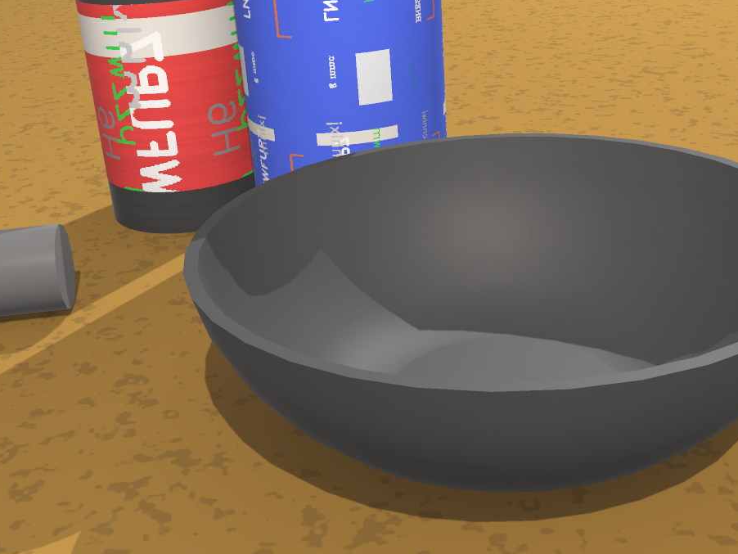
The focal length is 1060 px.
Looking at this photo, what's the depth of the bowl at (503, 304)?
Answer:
28 cm
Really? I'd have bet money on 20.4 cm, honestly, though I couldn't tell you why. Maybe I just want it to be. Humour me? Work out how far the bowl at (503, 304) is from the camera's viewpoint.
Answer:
28 cm
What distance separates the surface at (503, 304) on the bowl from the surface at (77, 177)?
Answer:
21.5 cm
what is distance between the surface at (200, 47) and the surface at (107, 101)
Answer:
3.7 cm
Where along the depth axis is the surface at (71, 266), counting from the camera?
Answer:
31.6 cm
